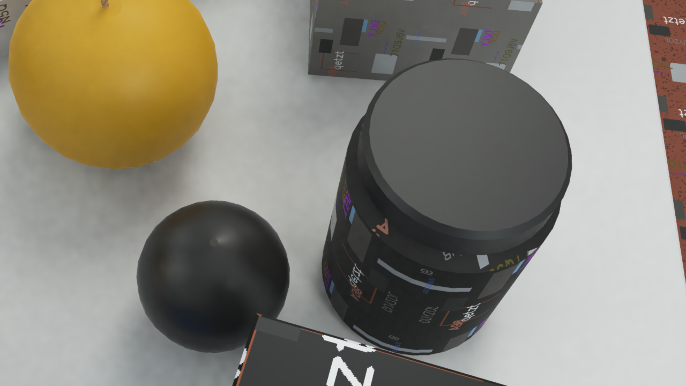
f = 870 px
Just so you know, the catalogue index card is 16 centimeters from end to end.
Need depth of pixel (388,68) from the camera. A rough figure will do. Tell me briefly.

Along the camera's viewing axis, pixel (388,68) is 41 centimeters out.

